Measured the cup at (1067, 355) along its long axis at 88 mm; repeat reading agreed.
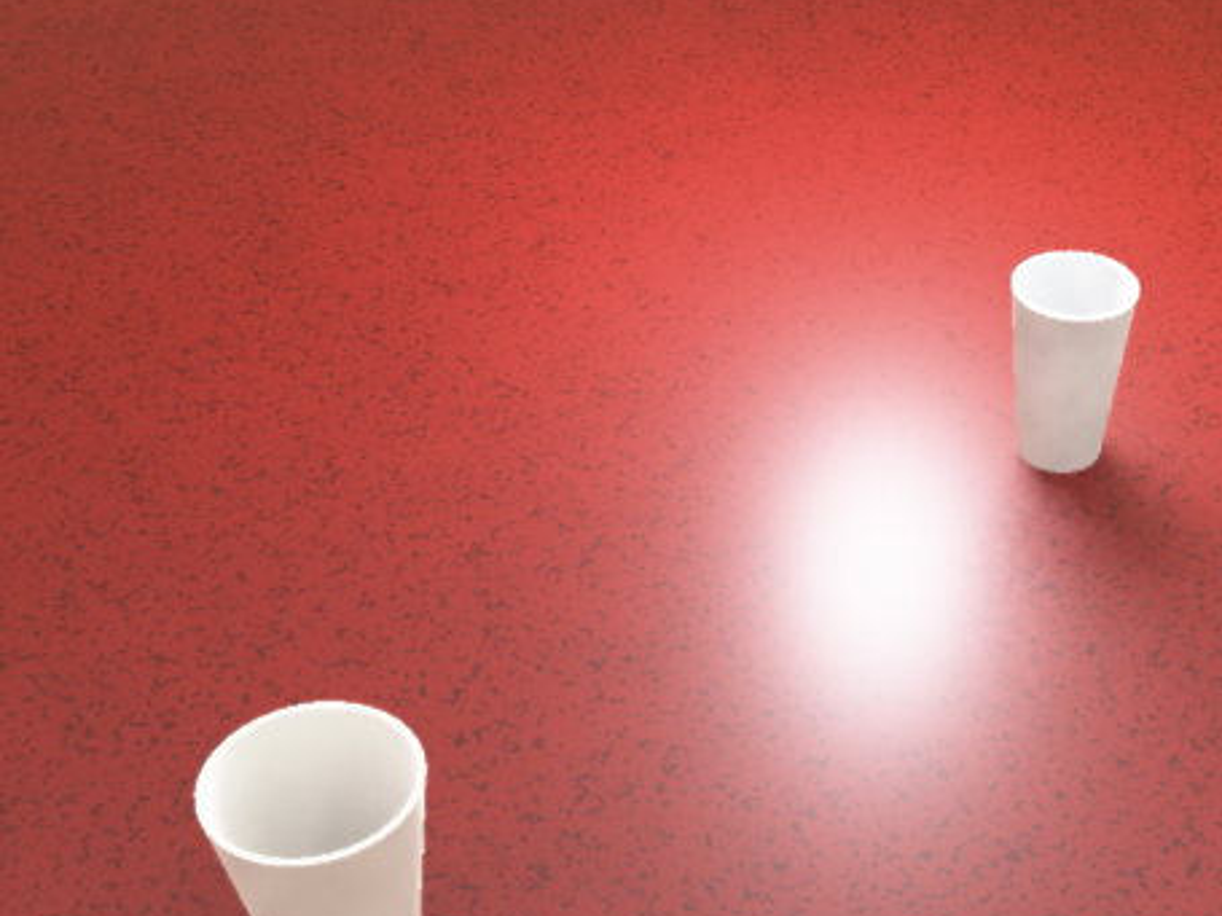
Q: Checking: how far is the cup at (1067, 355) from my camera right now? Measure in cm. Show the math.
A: Physical size = 8.8 cm, as given
Opposite edges: (1075, 253), (1075, 468)
Size in pixels = 468 − 253 = 215 px
Focal length ≈ 2020 px
Depth = focal length × physical size ÷ size in pixels = 2020 × 8.8 ÷ 215 = 82.7 cm
